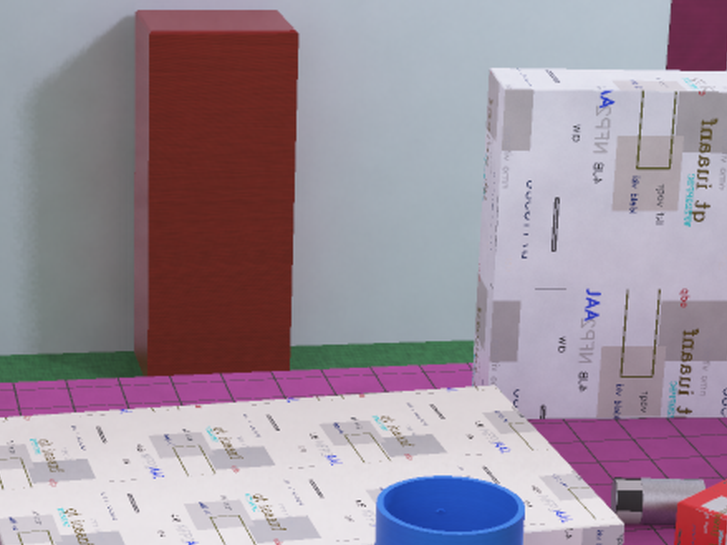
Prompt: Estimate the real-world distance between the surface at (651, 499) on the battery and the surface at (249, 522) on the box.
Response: about 10 in

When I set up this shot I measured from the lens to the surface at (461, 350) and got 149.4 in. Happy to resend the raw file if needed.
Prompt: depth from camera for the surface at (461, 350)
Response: 149.4 in

